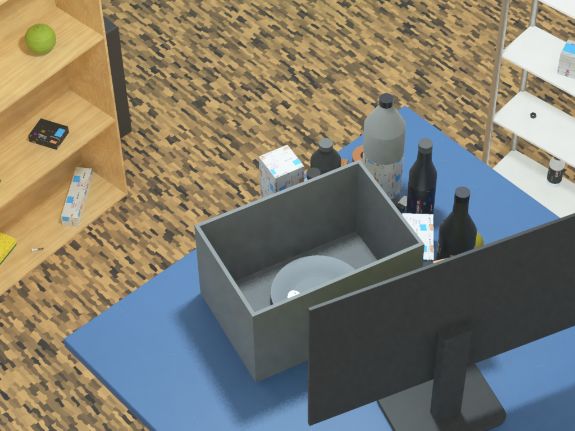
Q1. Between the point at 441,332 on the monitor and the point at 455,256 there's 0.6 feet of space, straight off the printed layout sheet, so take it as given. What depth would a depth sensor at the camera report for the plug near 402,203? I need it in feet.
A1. 10 feet

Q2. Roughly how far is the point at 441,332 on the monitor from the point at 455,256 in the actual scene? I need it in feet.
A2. 0.6 feet

